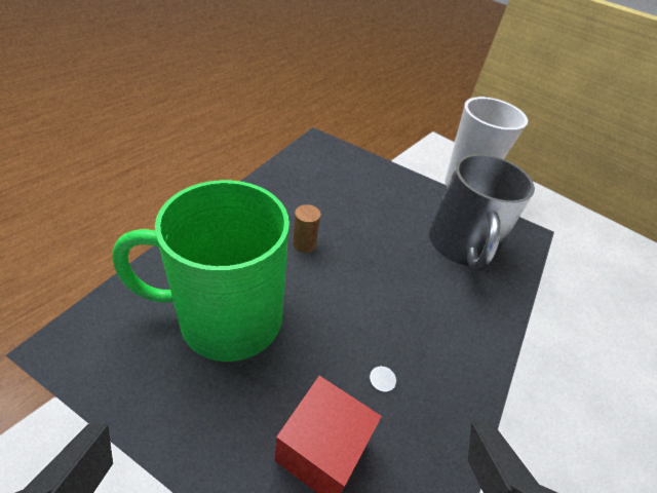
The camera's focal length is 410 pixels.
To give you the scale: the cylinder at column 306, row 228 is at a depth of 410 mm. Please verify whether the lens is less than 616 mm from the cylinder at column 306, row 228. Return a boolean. true
